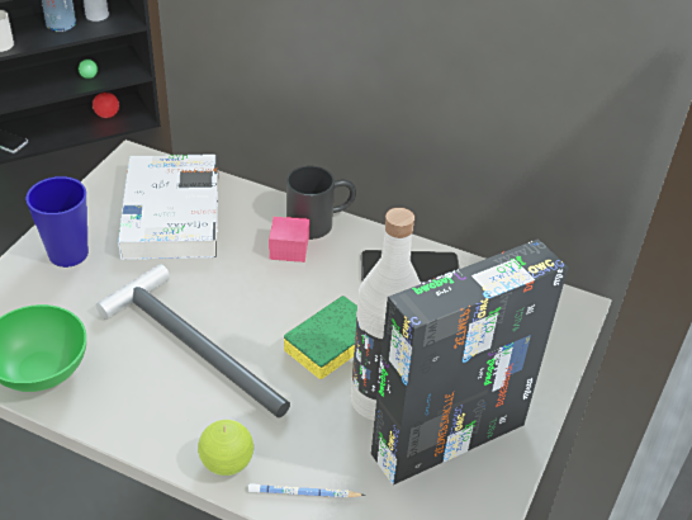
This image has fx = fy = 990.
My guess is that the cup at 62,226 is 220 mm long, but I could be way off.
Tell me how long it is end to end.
around 125 mm
